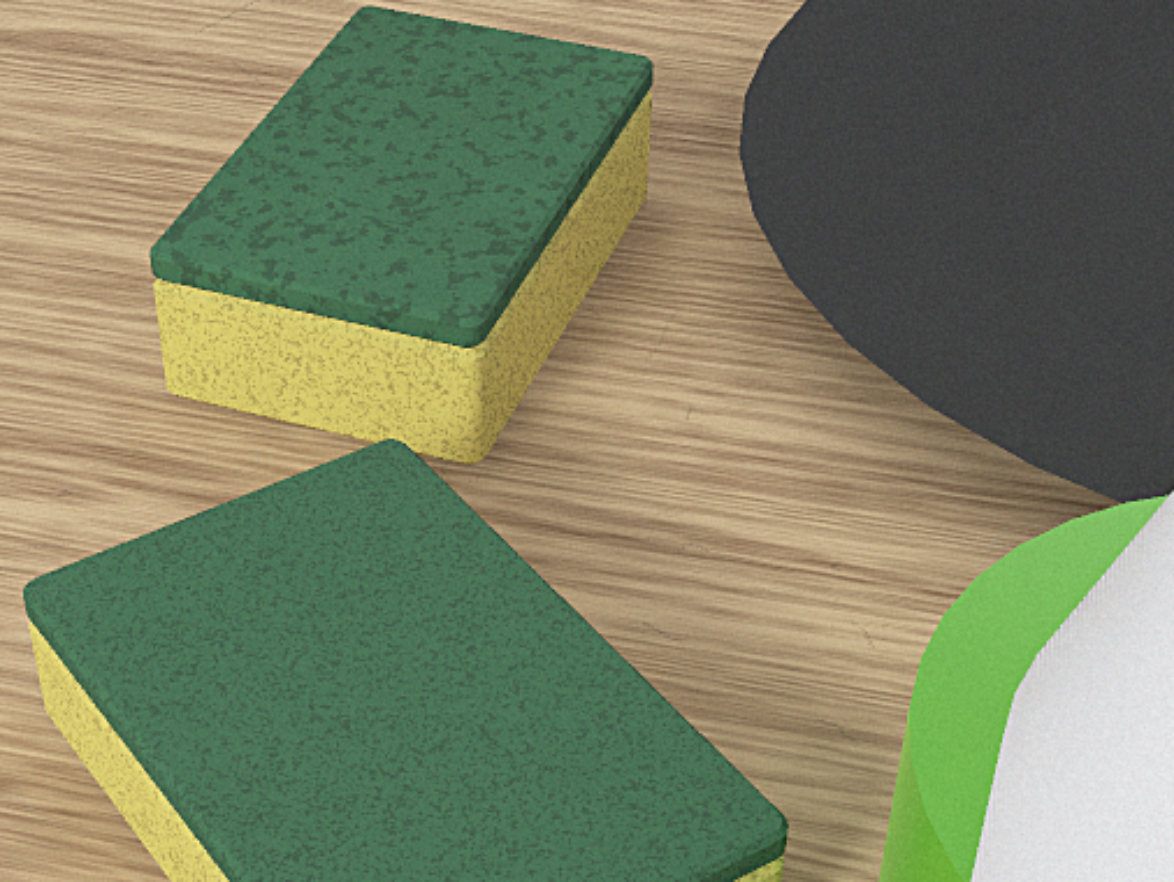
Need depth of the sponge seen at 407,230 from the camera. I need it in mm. 417
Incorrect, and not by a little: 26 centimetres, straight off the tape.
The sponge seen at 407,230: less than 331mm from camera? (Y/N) Y.
